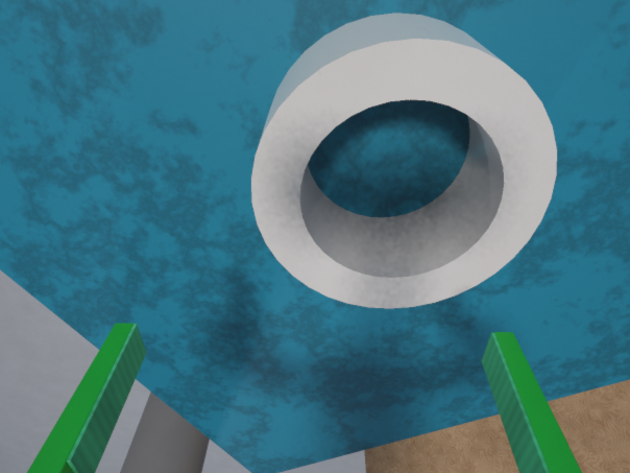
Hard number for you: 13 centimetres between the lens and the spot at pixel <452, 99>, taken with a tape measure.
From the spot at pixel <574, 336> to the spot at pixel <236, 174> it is 20.9 centimetres.
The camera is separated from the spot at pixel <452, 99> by 13 centimetres.
